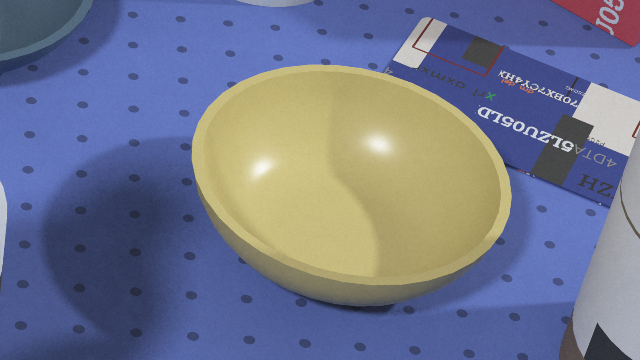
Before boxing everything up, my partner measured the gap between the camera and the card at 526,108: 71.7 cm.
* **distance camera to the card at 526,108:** 71.7 cm
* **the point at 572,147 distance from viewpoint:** 70.5 cm
